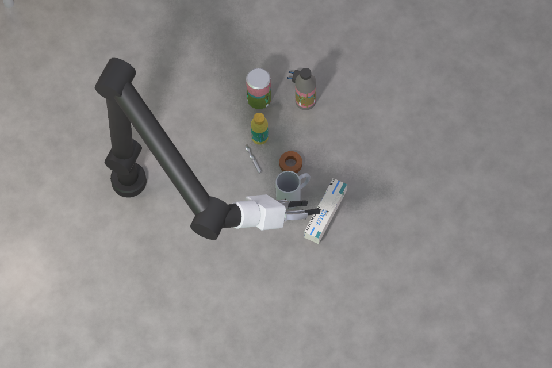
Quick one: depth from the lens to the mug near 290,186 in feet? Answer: Approx. 14.4 feet.
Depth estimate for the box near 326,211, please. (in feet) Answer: Approx. 14.2 feet.
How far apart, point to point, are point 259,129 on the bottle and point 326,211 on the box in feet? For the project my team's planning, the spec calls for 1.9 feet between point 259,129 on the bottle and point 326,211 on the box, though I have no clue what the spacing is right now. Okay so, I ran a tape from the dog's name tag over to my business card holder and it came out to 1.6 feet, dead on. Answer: Approx. 0.9 feet.
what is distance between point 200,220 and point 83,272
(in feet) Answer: Approx. 1.9 feet.
